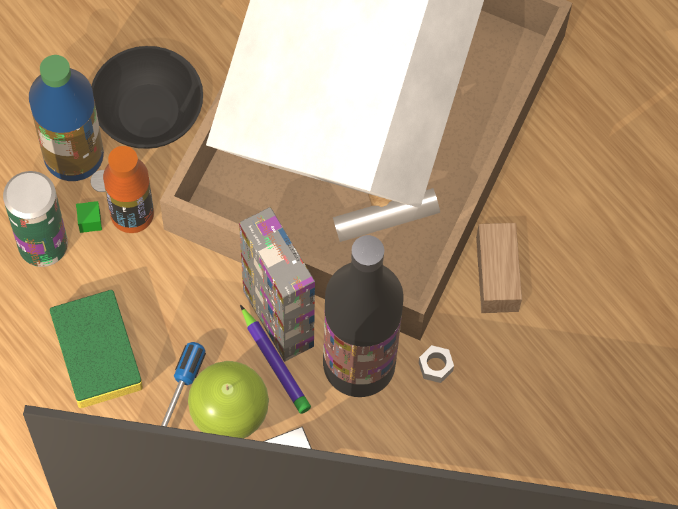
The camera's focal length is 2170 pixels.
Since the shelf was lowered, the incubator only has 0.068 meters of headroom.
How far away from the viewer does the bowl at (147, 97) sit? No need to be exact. 2.4 meters.
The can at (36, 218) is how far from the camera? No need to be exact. 2.2 meters.
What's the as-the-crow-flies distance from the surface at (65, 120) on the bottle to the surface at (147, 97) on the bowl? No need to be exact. 0.2 meters.
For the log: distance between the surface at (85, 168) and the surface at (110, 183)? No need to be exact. 0.1 meters.
